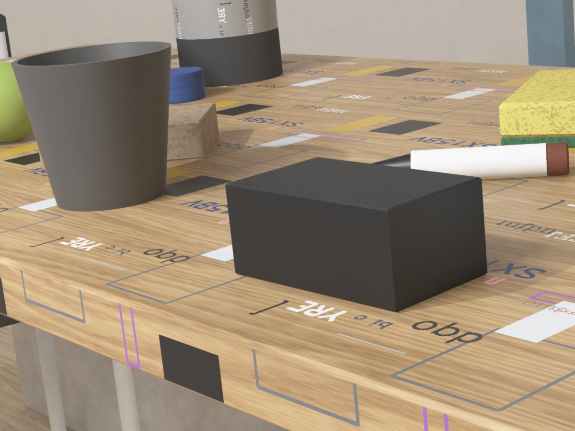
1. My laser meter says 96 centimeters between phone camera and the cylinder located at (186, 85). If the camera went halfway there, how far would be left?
48 centimeters
